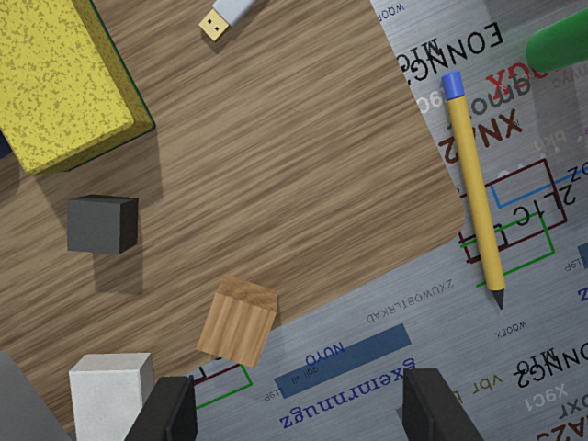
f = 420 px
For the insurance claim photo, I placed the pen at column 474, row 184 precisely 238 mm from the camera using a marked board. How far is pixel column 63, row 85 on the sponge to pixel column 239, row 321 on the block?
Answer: Around 144 mm
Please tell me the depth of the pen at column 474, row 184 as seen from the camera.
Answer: 238 mm
